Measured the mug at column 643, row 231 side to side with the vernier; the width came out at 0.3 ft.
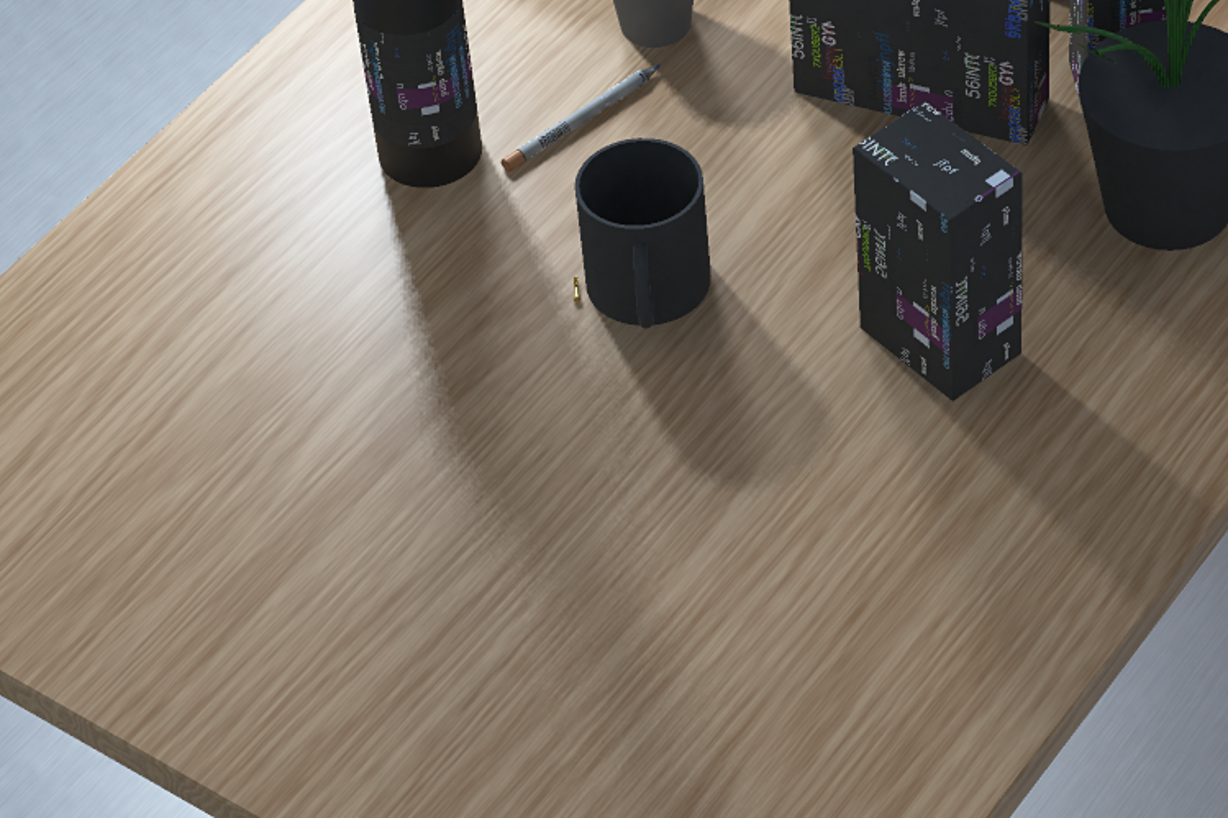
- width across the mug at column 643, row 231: 0.3 ft
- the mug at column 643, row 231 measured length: 0.5 ft
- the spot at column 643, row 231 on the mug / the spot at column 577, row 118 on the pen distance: 0.8 ft
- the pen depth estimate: 9.8 ft
